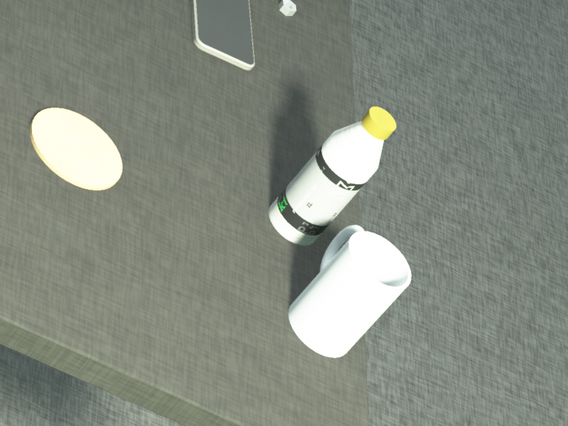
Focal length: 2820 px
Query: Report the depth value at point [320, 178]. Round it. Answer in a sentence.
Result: Measured from the camera, point [320, 178] is 2.6 m away.
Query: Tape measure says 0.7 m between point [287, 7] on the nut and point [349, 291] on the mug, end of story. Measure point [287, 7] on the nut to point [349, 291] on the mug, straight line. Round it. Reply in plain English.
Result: Straight-line distance, point [287, 7] on the nut to point [349, 291] on the mug: 0.7 m.
